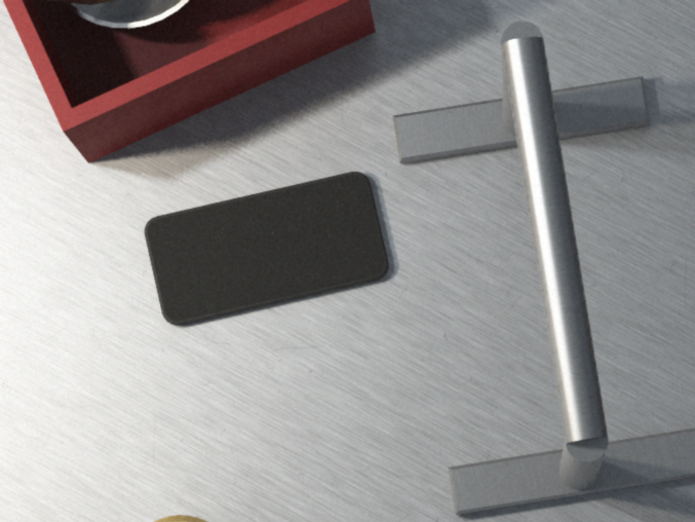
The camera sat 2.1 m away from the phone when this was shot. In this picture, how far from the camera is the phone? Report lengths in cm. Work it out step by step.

Distance from the camera = 210.0 cm (from the question)
Answer: 210.0 cm
